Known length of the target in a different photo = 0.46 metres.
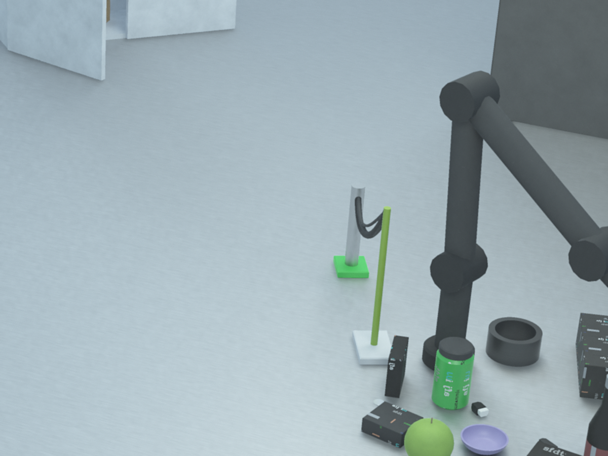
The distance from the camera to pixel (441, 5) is 4.94 metres.
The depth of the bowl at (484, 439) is 2.9 metres.
